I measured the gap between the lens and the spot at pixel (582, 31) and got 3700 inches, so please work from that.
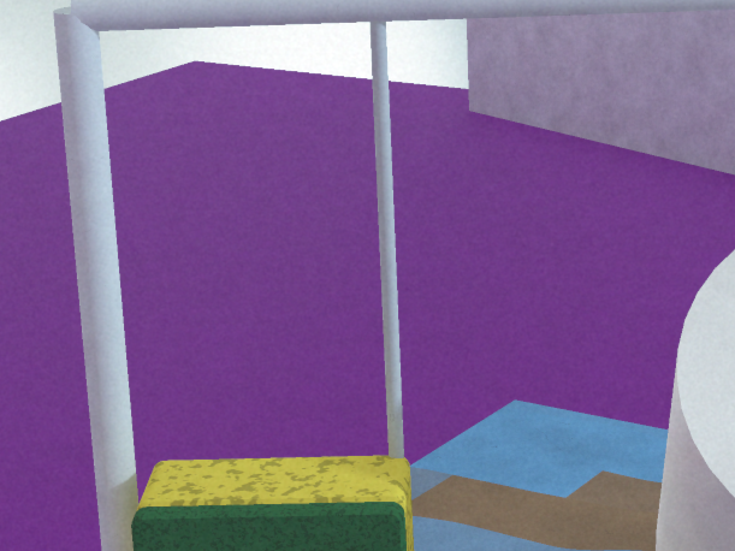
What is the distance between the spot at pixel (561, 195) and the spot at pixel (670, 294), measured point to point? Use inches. 30.8 inches
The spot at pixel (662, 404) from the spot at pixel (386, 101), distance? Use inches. 127 inches
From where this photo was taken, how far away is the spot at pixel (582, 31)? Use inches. Roughly 212.6 inches. The 3700 inches figure must have the wrong number or unit.
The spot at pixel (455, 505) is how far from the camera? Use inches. 42 inches
